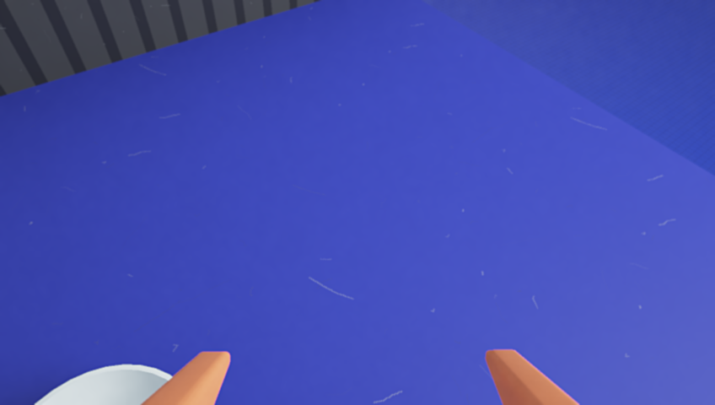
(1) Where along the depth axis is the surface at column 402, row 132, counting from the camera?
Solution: 518mm
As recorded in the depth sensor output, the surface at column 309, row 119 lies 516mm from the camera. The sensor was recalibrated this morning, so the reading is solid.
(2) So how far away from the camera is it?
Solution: 516mm
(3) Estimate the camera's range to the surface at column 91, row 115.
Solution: 500mm
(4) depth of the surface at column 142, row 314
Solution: 353mm
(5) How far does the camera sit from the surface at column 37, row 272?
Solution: 372mm
